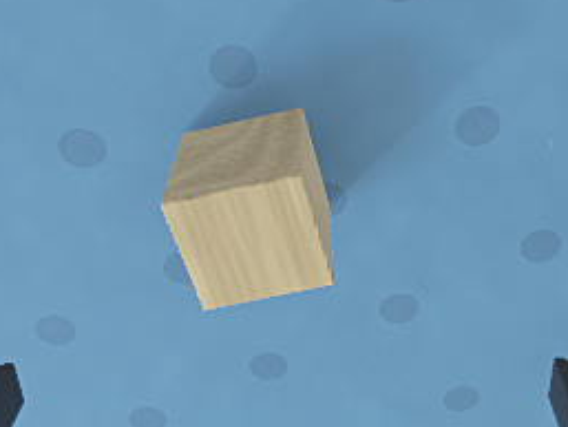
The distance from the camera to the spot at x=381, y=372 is 29 cm.
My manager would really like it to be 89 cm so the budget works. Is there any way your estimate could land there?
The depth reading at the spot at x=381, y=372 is 29 cm.
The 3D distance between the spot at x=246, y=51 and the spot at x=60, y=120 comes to 6 cm.
